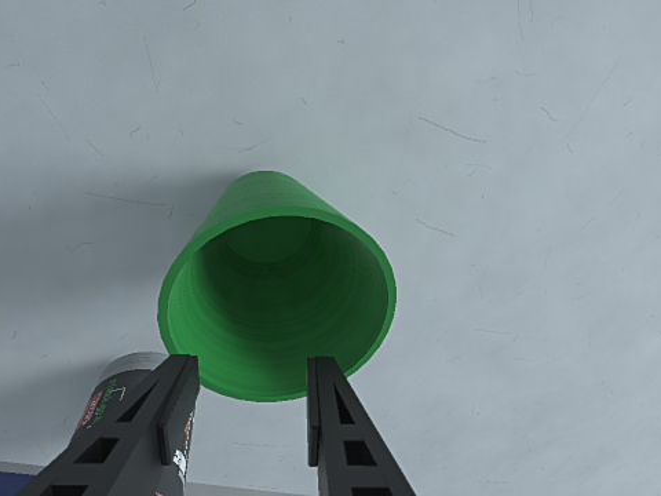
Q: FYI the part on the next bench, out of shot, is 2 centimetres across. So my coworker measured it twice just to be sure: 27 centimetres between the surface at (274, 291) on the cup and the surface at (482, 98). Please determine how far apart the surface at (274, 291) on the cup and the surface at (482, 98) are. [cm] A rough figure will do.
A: 27
